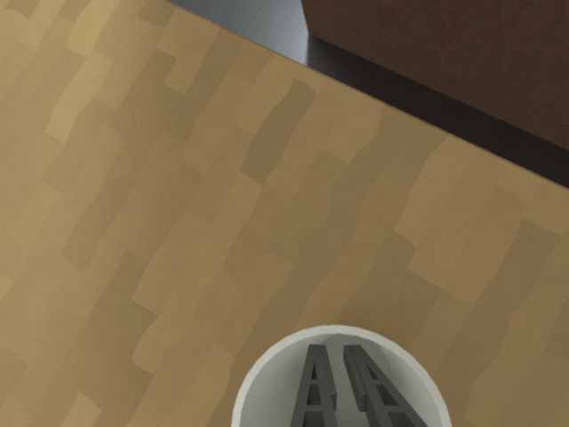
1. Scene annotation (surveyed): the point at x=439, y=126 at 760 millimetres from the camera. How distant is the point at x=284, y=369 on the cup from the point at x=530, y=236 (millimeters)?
It comes to 121 millimetres.
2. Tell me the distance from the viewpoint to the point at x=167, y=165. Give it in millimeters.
The camera is 232 millimetres from the point at x=167, y=165.
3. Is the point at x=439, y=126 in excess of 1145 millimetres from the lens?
no
